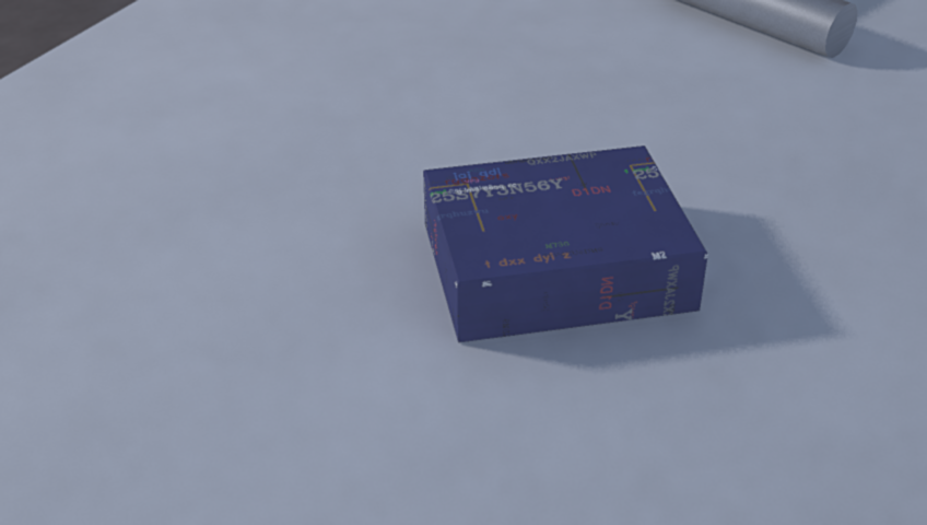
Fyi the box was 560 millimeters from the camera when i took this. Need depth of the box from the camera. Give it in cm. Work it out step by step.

Distance from the camera = 56.0 cm (your figure)
There's nothing to calculate: the depth is 56.0 cm.
